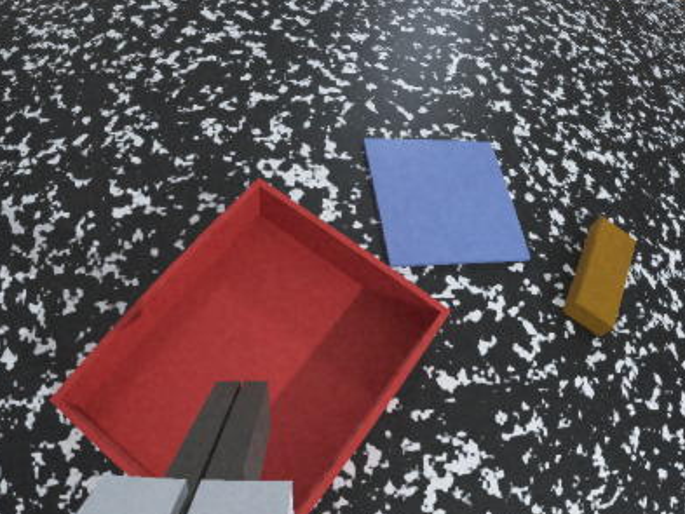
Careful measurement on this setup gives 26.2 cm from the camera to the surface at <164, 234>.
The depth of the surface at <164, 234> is 26.2 cm.
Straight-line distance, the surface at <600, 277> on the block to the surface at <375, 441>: 16.3 cm.
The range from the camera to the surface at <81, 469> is 19.9 cm.
